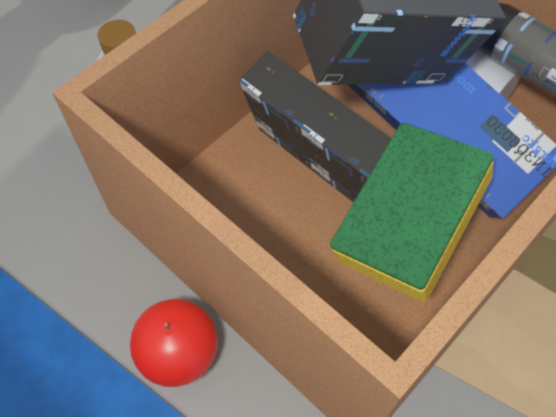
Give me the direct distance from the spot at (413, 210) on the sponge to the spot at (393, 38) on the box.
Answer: I'd say 4.6 inches.
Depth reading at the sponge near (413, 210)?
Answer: The camera is 17.1 inches from the sponge near (413, 210).
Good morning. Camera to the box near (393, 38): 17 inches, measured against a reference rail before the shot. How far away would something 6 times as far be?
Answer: It works out to 102 inches.
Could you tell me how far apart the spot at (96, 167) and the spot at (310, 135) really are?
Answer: It comes to 6.8 inches.
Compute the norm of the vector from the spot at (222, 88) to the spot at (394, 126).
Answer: 6.3 inches
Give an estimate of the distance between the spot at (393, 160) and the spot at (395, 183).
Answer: I get 0.7 inches.
